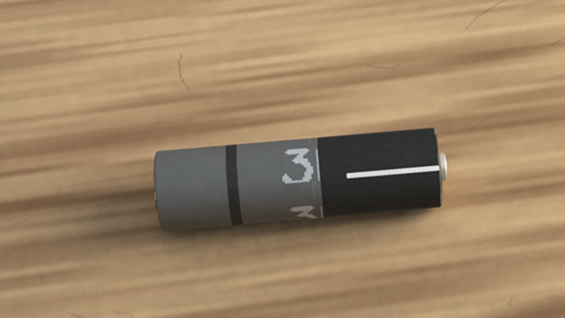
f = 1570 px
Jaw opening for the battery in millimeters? about 14 mm
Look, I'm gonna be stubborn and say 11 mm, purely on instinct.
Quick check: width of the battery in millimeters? about 14 mm
